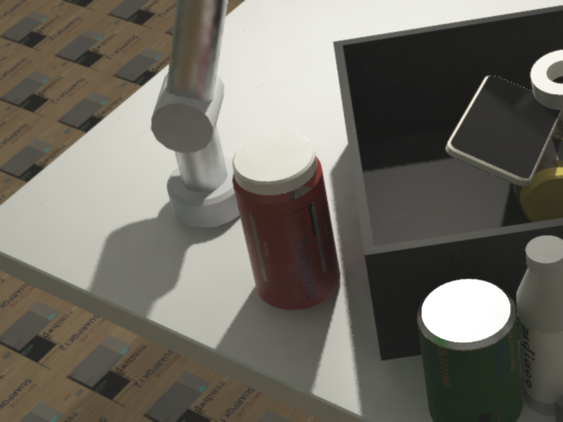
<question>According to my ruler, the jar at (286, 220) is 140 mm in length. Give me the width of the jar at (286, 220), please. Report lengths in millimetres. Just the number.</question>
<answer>66</answer>
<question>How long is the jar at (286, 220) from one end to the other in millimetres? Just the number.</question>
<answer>140</answer>
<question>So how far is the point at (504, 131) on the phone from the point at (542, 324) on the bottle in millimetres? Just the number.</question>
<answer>210</answer>
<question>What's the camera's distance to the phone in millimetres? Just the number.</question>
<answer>1150</answer>
